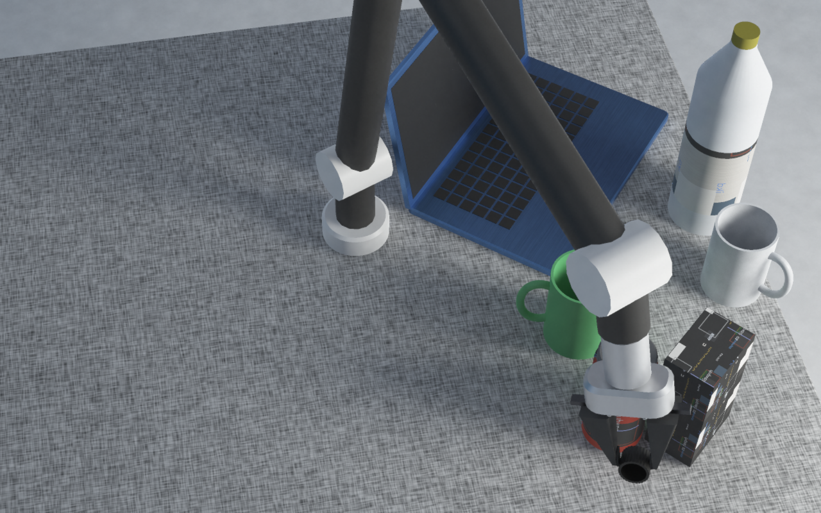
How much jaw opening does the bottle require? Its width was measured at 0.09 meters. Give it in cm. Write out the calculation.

Actual span = 9.0 cm (from the question)
There's nothing to calculate: the width is 9.0 cm.
